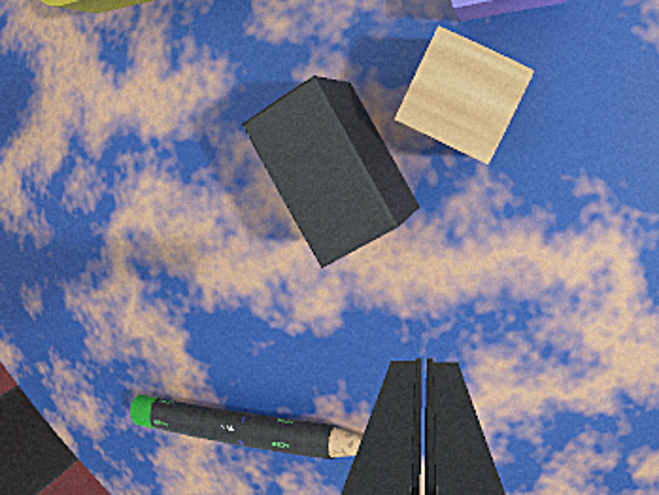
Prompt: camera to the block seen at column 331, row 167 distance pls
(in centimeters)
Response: 18 cm

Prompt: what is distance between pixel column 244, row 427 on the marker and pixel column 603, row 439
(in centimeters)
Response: 16.2 cm

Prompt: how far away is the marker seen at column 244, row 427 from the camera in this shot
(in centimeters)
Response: 25.2 cm

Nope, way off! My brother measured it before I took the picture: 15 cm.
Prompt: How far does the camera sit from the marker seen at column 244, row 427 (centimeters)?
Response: 15 cm

